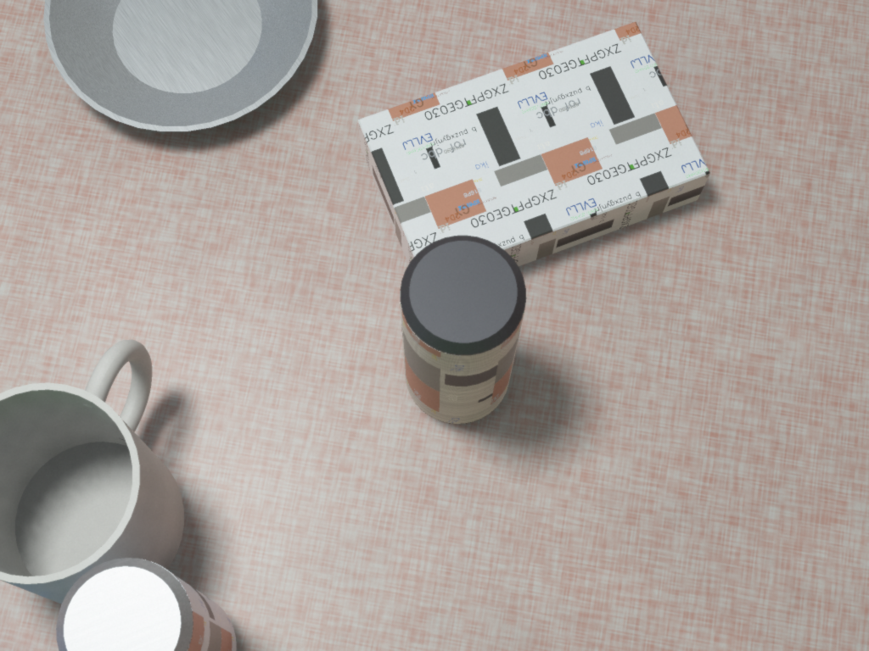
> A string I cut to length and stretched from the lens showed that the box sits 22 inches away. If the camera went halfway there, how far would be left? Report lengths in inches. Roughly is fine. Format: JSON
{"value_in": 11}
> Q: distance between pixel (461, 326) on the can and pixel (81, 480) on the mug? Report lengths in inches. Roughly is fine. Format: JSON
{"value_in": 7}
